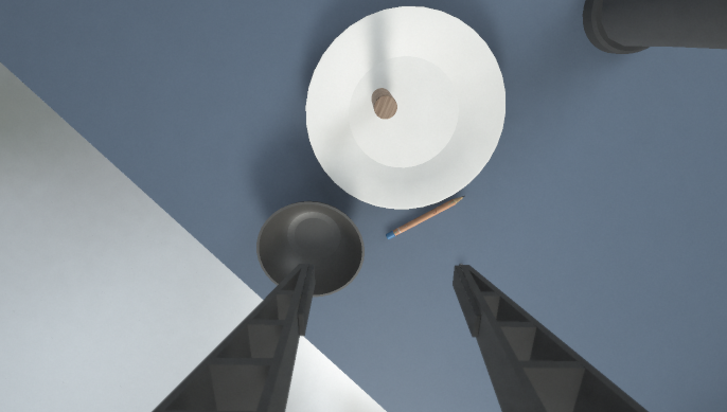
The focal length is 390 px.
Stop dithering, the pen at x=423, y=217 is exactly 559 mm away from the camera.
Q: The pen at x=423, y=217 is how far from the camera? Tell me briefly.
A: The pen at x=423, y=217 is at a depth of 559 mm.
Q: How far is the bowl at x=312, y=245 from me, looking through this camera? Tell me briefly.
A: In camera coordinates, the bowl at x=312, y=245 has a depth of 577 mm.
